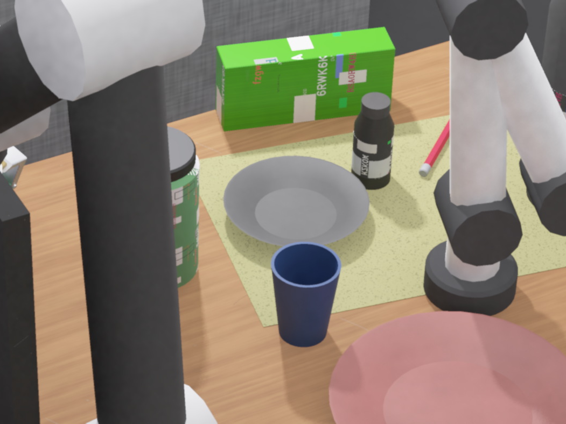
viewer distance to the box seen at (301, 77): 2.48 metres
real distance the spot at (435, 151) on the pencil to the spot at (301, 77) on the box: 0.16 metres
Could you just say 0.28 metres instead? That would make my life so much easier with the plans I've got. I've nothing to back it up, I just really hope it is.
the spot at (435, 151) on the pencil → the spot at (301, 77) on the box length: 0.16 metres
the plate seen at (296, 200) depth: 2.4 metres
